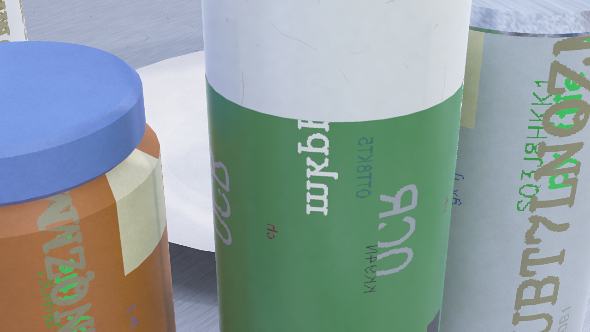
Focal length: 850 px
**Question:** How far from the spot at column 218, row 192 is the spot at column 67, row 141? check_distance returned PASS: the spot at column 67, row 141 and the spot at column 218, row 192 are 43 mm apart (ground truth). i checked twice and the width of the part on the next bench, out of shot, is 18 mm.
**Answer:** 43 mm

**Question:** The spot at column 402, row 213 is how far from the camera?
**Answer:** ~221 mm

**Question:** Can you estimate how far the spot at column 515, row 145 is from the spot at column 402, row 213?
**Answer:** ~63 mm

